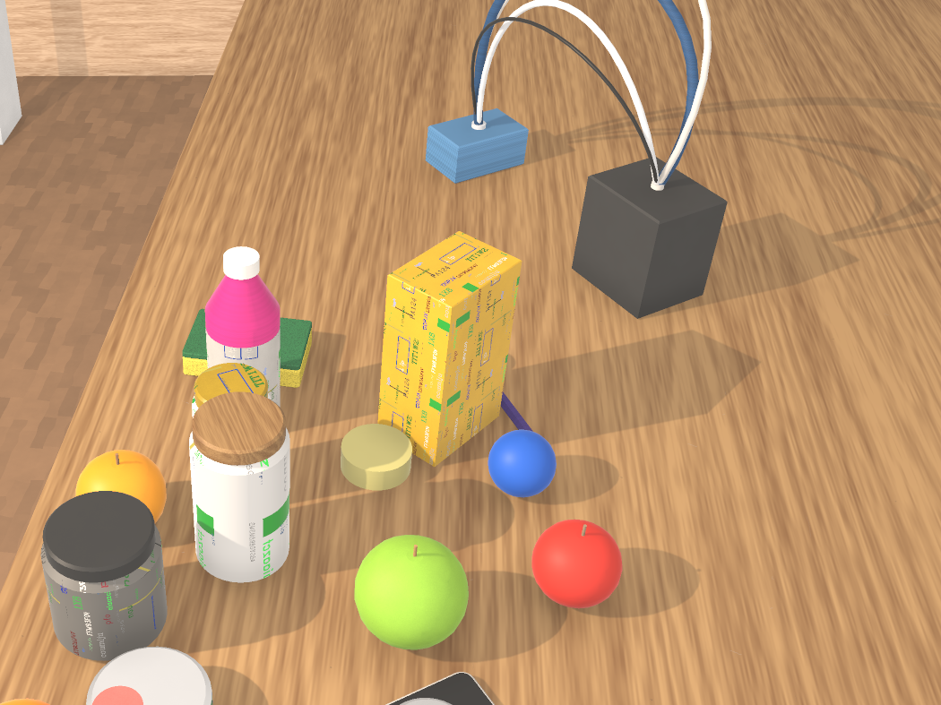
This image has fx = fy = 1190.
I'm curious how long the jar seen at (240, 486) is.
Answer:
0.15 m
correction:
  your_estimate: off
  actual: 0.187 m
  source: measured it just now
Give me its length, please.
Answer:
0.187 m
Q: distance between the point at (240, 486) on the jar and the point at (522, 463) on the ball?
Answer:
0.313 m
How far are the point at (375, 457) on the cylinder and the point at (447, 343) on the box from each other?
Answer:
0.157 m
